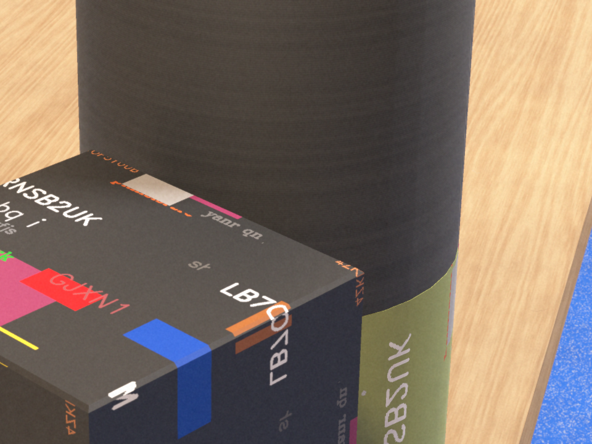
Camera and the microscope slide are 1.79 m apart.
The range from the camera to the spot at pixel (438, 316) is 0.44 m.
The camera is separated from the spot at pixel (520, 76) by 0.95 m.
